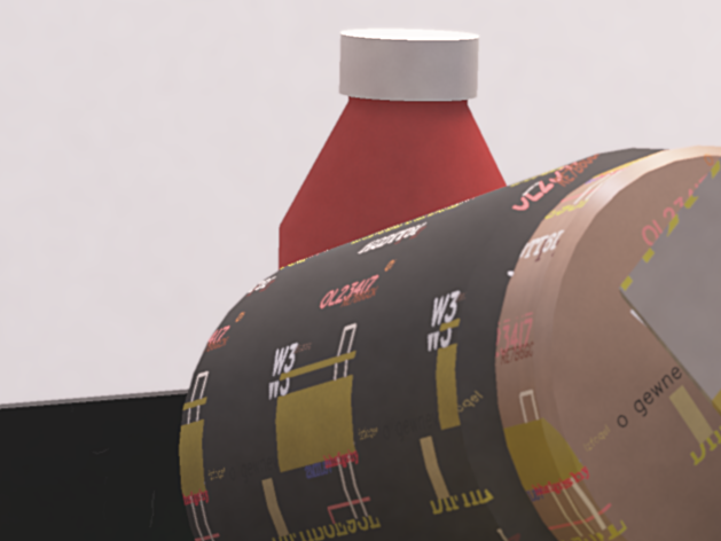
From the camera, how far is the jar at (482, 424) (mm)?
603
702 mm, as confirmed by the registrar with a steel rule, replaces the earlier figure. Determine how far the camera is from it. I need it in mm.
702
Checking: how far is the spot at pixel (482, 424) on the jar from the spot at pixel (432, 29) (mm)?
4667
